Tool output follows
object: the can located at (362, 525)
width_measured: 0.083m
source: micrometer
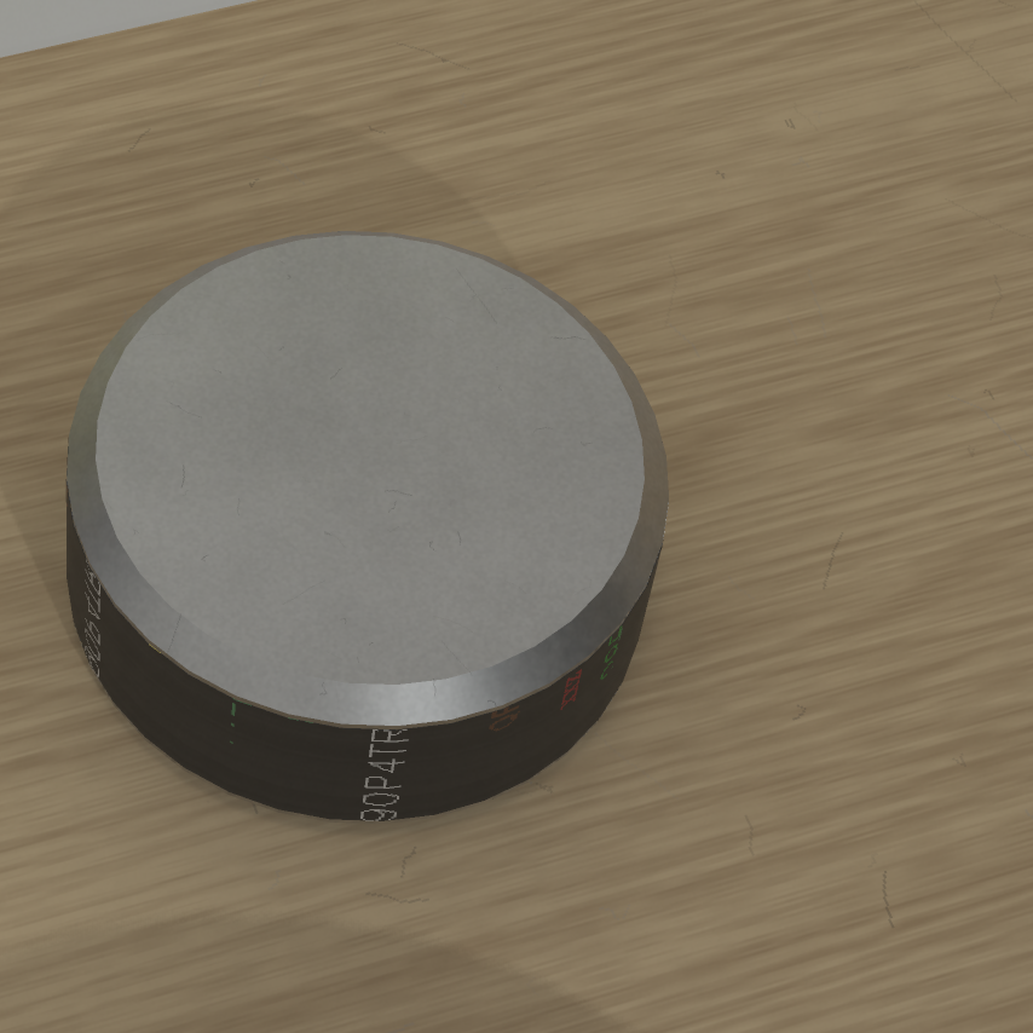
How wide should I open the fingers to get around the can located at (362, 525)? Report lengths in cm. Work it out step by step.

Real span ≈ 8.3 cm (your figure)
No estimate is needed, so the answer is 8.3 cm.
